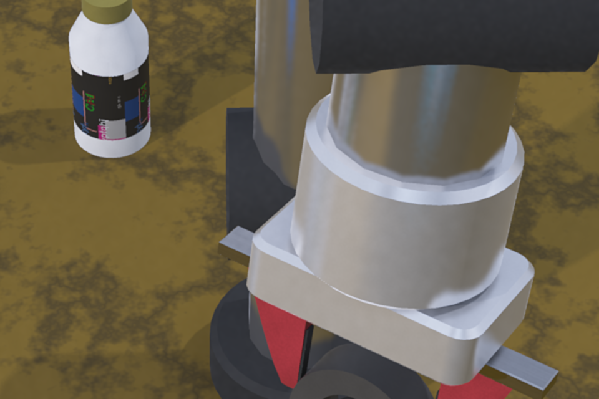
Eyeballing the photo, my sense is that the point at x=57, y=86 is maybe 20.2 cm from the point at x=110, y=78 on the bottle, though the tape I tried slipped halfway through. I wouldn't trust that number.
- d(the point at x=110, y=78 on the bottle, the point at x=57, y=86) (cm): 10.1
